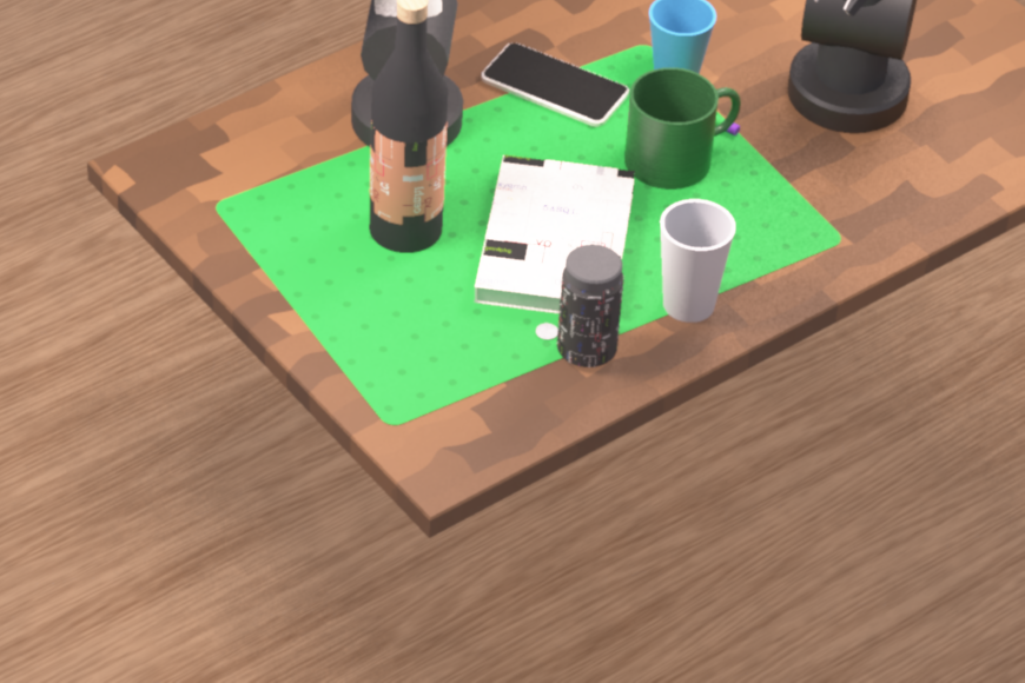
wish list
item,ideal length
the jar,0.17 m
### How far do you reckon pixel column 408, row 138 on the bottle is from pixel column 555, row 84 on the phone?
0.34 m.

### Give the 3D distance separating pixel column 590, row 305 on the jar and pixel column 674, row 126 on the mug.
0.29 m.

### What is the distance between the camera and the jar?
3.04 m.

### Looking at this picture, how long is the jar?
0.13 m.

